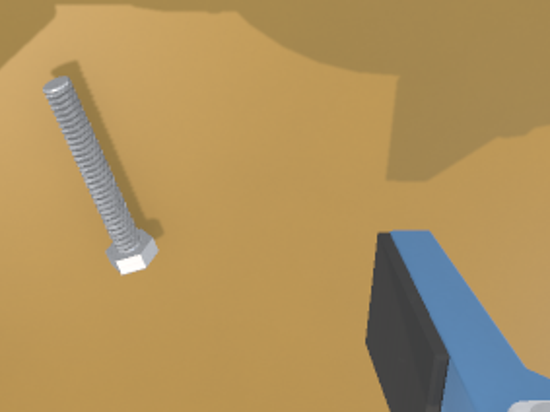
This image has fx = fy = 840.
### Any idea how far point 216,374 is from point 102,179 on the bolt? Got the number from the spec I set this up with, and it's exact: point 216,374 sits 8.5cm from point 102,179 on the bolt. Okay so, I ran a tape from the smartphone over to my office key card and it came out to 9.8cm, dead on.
The answer is 8.5cm.

